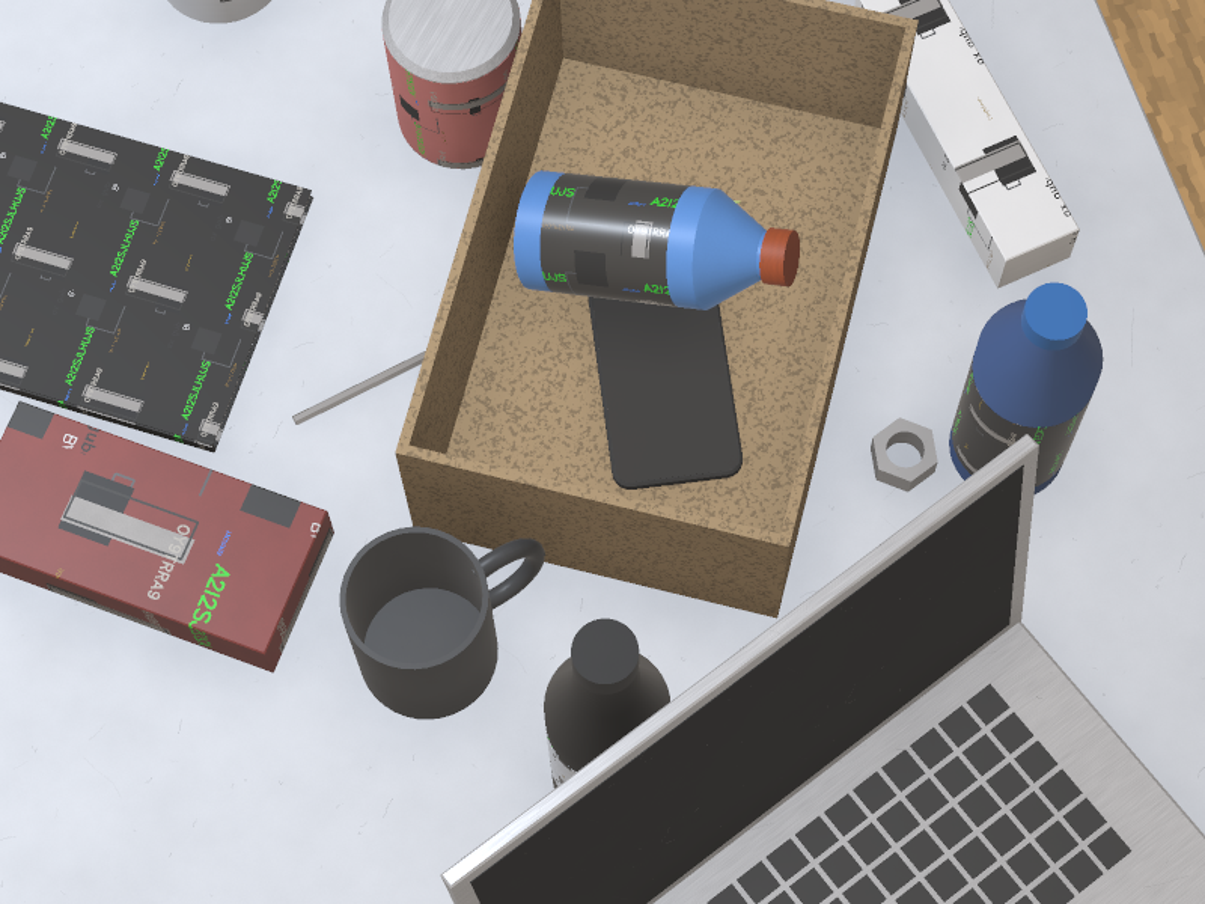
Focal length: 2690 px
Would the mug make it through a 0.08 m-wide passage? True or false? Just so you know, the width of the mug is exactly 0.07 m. true
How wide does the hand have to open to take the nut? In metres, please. 0.03 m
